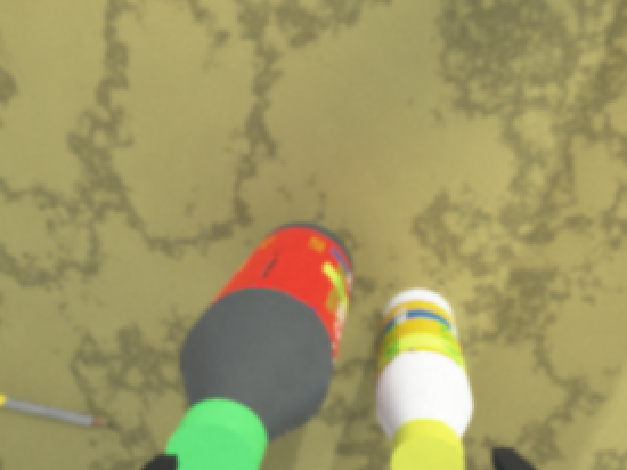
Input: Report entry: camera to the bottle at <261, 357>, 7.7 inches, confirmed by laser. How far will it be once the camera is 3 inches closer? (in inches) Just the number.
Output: 4.7
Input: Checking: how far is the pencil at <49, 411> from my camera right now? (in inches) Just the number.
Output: 15.6
